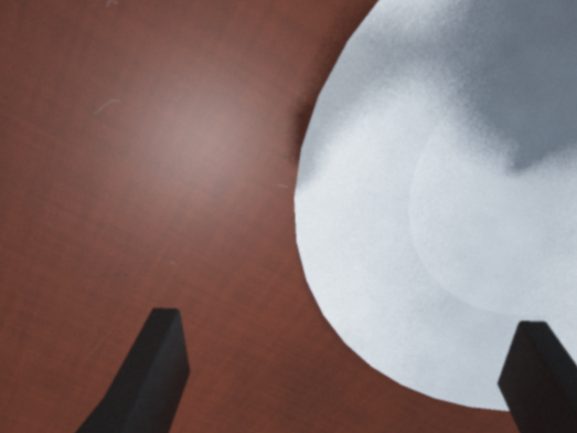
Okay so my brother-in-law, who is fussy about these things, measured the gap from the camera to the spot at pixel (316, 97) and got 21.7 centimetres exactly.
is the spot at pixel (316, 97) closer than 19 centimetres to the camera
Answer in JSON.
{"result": false}
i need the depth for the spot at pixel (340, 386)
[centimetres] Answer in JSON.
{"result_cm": 32.1}
